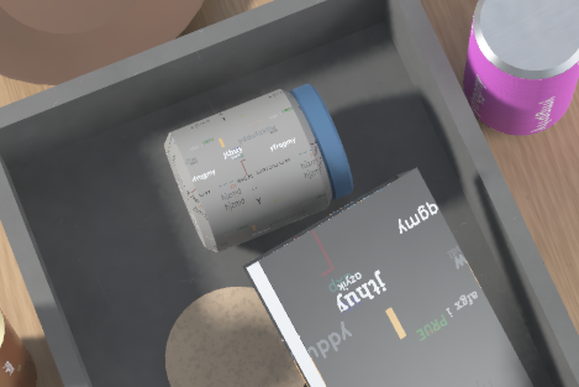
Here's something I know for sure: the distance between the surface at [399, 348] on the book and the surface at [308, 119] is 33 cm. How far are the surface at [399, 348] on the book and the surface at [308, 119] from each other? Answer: 33 cm
